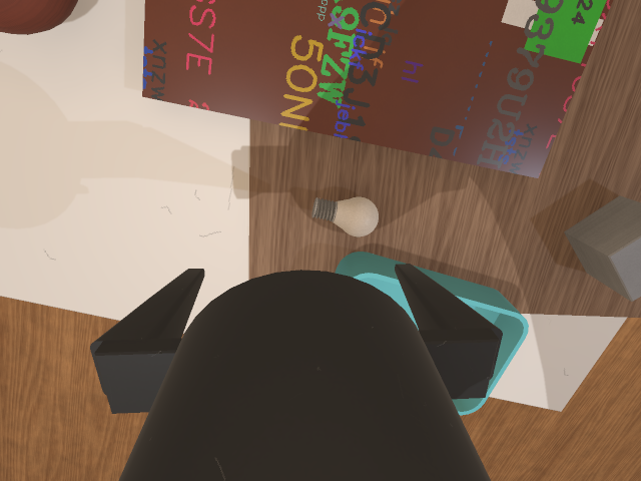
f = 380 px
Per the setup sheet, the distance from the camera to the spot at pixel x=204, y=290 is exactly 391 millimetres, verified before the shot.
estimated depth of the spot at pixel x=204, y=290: 391 millimetres.
